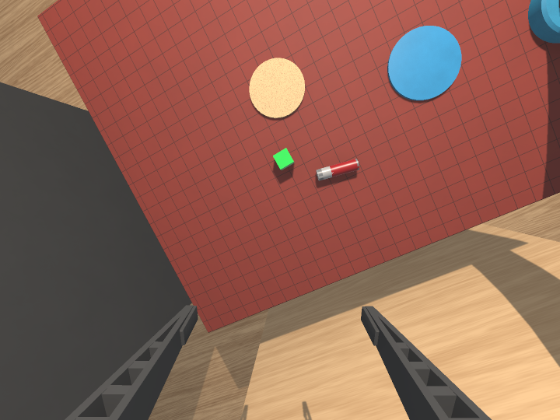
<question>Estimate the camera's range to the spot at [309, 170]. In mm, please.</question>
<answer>361 millimetres</answer>
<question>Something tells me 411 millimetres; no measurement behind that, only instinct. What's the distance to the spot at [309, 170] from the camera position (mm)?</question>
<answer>361 millimetres</answer>
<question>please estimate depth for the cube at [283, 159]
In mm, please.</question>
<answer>338 millimetres</answer>
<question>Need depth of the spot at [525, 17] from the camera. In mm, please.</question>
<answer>303 millimetres</answer>
